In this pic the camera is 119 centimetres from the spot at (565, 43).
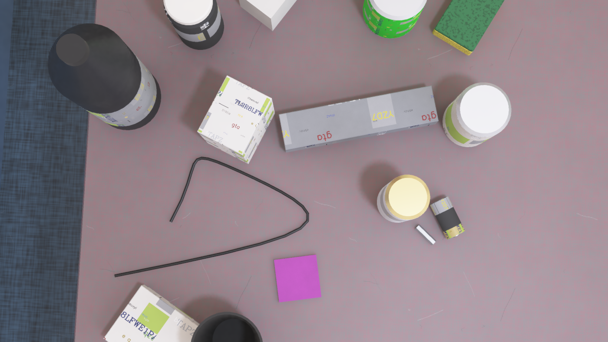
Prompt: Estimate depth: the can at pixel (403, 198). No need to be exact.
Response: 105 centimetres

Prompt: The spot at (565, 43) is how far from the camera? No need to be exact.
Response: 119 centimetres

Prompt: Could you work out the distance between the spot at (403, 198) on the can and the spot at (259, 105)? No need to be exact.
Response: 19 centimetres

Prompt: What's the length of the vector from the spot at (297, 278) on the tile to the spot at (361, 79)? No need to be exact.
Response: 26 centimetres

